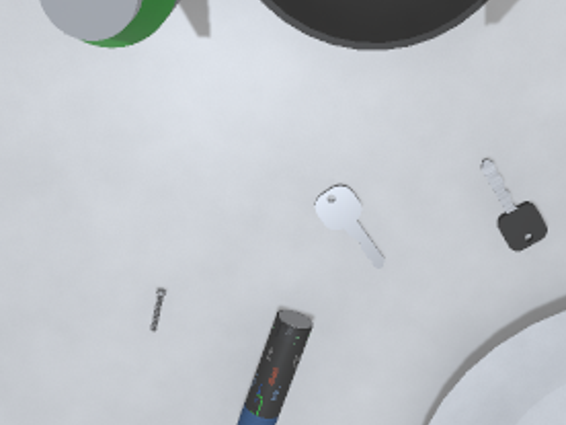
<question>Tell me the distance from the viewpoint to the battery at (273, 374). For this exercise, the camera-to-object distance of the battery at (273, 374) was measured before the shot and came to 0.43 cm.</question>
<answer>Roughly 0.435 meters. The 0.43 cm figure must have the wrong number or unit.</answer>
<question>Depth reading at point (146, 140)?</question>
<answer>0.413 meters.</answer>
